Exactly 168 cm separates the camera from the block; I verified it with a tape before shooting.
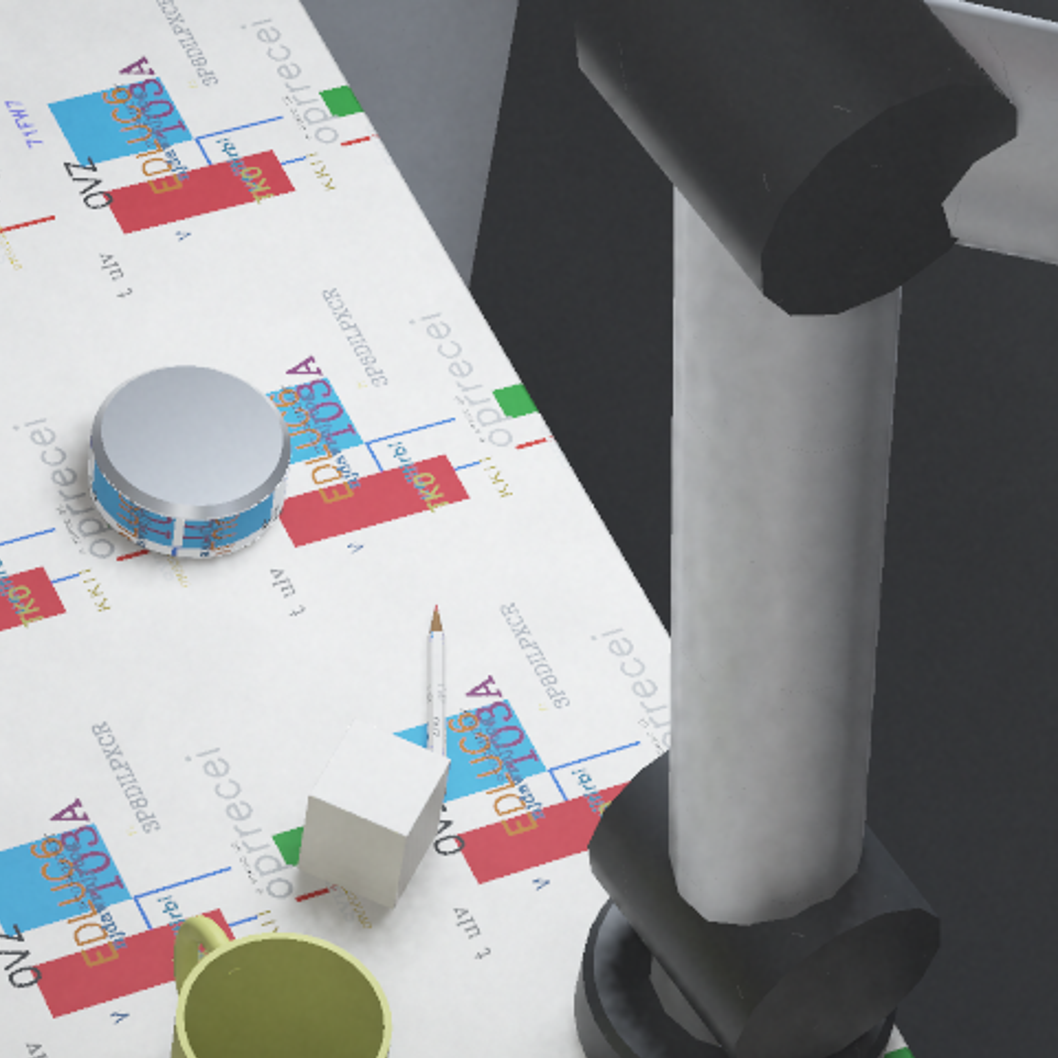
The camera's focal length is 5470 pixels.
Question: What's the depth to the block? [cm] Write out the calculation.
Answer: Depth = 168.0 cm (your figure)
Answer: 168.0 cm
